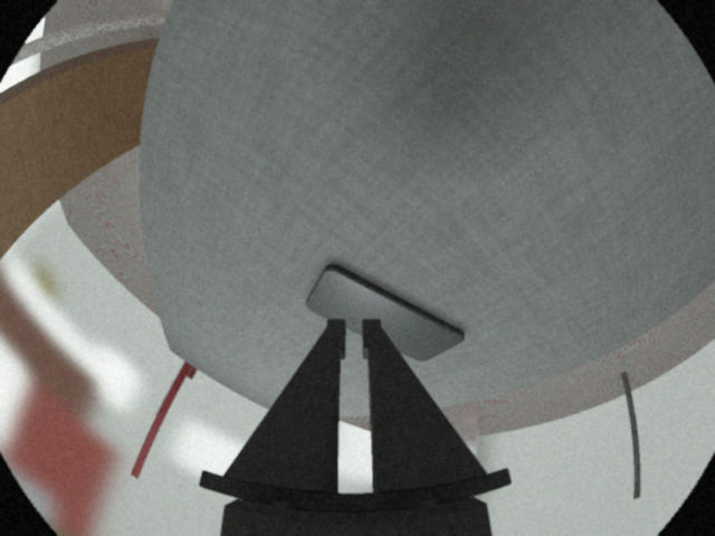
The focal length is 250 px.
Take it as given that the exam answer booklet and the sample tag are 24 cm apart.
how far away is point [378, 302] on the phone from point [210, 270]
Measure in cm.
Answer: 20.1 cm
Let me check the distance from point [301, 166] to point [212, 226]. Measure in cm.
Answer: 12 cm
